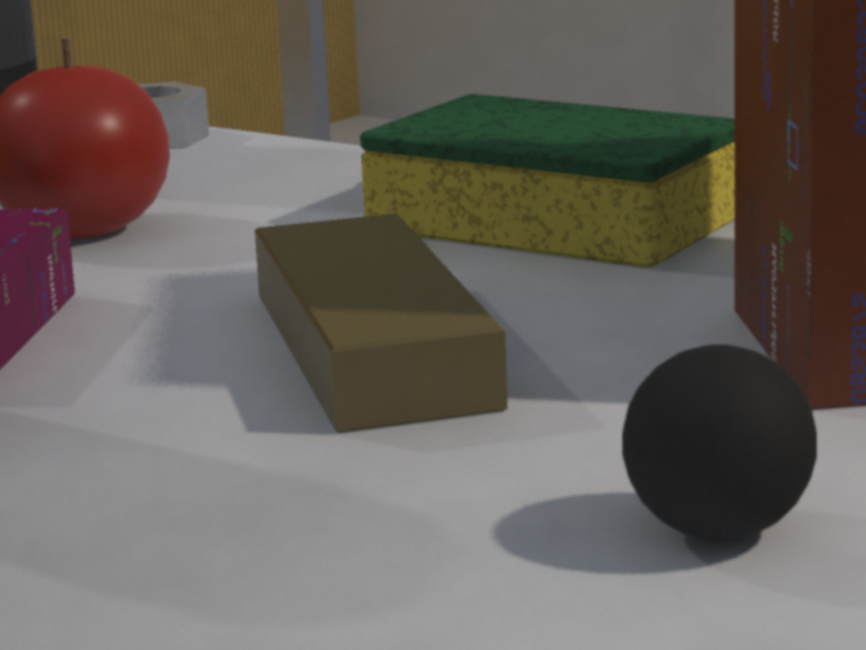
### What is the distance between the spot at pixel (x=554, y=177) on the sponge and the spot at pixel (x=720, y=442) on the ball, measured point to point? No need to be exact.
Approximately 24 centimetres.

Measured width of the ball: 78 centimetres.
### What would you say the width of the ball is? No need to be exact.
That 78 centimetres doesn't fit this picture. I'd estimate 4 centimetres.

